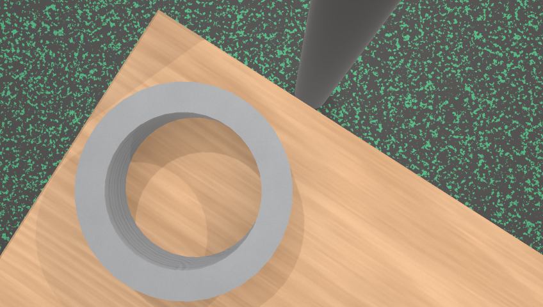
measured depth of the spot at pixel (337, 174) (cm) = 20
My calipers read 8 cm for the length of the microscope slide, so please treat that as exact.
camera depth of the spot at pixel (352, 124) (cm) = 100
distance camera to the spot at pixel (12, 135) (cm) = 103
